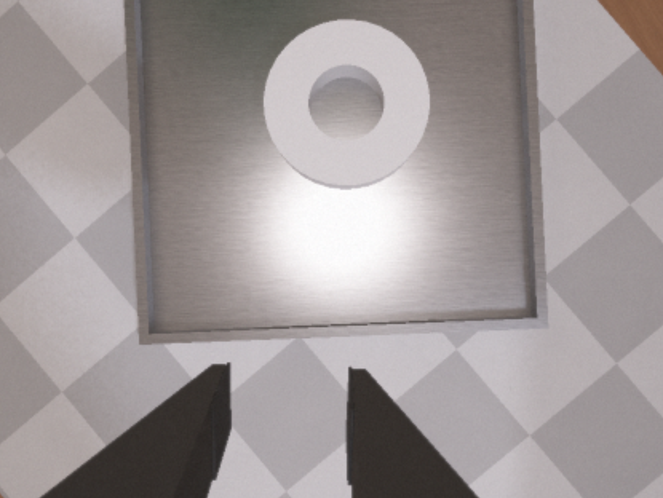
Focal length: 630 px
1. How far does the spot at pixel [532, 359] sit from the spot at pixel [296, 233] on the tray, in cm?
Roughly 12.1 cm.
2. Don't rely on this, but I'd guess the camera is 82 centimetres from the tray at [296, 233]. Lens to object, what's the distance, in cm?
It's 28.3 cm away.
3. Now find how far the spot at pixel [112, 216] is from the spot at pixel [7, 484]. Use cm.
roughly 13.4 cm
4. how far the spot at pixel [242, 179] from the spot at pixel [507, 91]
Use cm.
Close to 12.5 cm.
